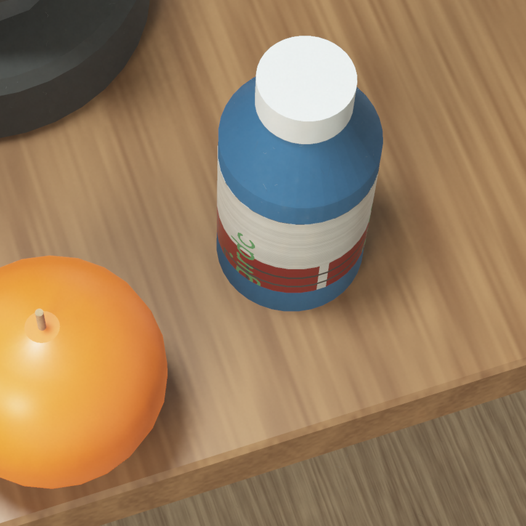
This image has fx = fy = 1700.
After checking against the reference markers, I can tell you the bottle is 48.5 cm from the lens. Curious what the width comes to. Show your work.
Depth = 48.5 cm (your figure)
Endpoints: (217, 160), (375, 186)
Size in pixels = sqrt((375 - 217)**2 + (186 - 160)**2) = 160 px
Real size = depth * size in pixels / focal length = 48.5 * 160 / 1700 = 4.6 cm
